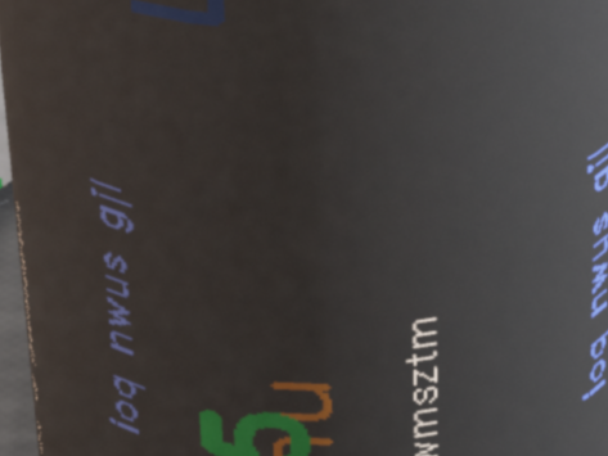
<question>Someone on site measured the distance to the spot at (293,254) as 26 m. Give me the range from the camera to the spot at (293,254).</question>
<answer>That 26 m doesn't fit this picture. I'd estimate 0.279 m.</answer>
